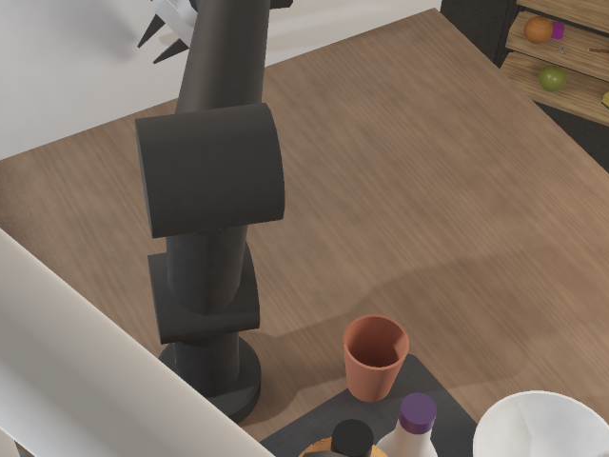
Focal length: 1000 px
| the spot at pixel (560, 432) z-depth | 107.2 cm |
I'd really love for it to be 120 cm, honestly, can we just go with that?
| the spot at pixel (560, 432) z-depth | 107.2 cm |
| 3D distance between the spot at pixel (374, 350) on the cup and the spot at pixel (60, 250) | 40.3 cm |
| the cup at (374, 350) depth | 110.8 cm |
